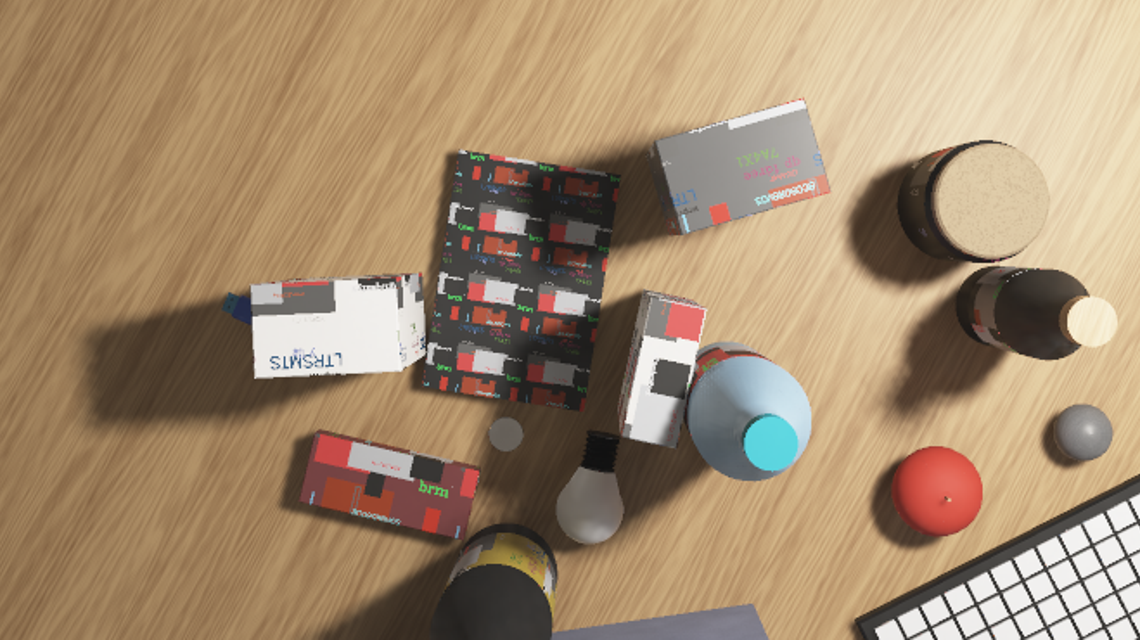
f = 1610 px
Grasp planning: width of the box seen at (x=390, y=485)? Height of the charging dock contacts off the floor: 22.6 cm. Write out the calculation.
Depth ≈ 117.1 cm
Edge pixels: (381, 519), (398, 448)
Size in the image = √((398 - 381)² + (519 - 448)²) = 73 px
Real size = depth · size in the image / focal length = 117.1 · 73 / 1610 = 5.3 cm
